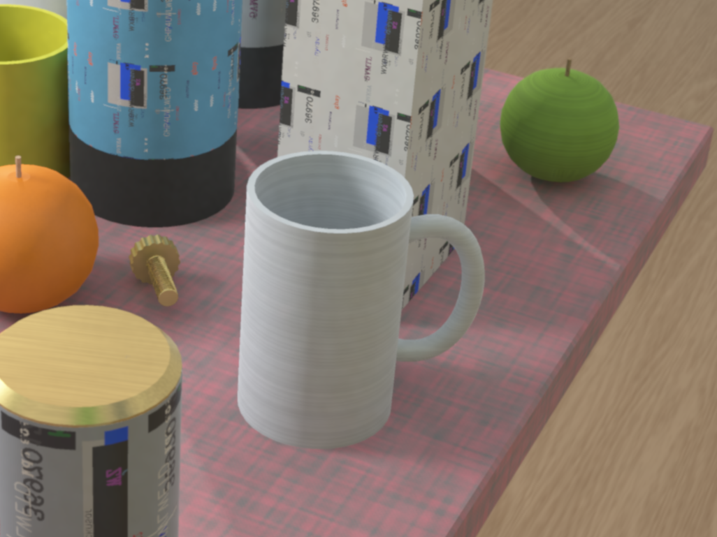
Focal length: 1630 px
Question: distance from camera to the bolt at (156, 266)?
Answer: About 78.3 cm.

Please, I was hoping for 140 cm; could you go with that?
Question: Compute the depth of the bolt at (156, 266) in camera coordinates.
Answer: About 78.3 cm.

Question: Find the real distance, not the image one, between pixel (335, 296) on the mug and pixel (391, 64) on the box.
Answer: About 11.9 cm.

